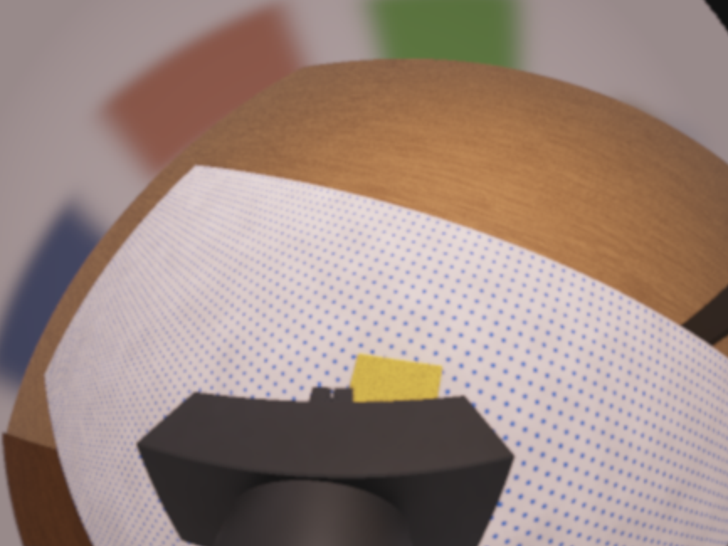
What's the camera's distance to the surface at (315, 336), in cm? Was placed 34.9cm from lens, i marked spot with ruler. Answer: That's 34.9cm.
